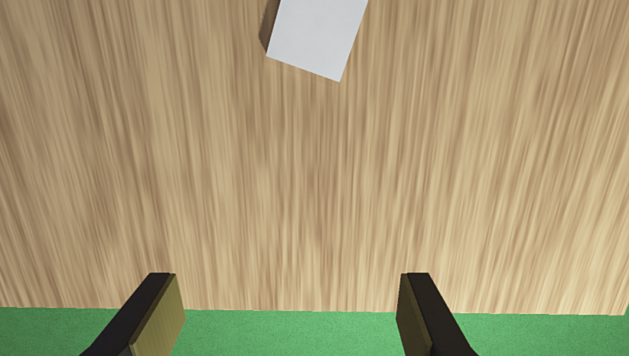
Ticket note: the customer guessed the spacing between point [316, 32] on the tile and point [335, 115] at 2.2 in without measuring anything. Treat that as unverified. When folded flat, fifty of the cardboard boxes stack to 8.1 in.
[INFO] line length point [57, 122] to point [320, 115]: 10.1 in
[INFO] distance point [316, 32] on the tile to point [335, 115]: 3 in
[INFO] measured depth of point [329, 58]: 11.5 in
